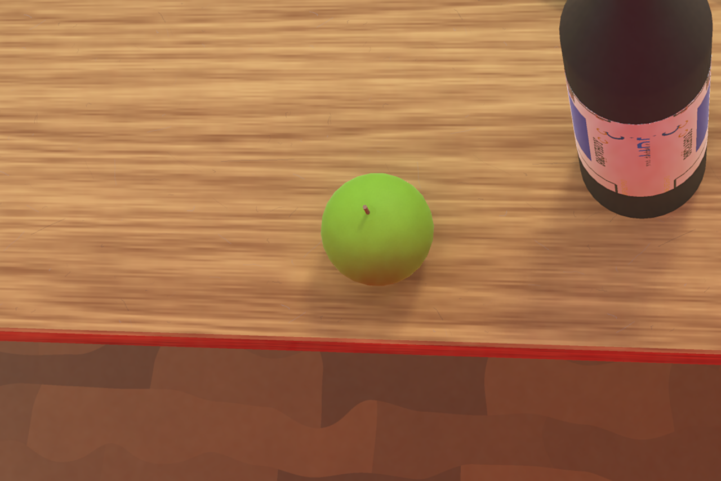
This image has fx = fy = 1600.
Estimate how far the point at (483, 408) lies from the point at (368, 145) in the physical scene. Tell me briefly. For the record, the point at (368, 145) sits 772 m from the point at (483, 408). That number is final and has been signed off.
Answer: I think there's been a mix-up: it looks like 772 millimeters, not 772 m.
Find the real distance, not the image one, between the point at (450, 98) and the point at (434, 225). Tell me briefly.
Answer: Straight line: 85 millimeters.
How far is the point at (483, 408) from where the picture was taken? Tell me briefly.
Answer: I'd say 1735 millimeters.
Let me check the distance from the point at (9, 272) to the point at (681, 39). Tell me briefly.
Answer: About 475 millimeters apart.
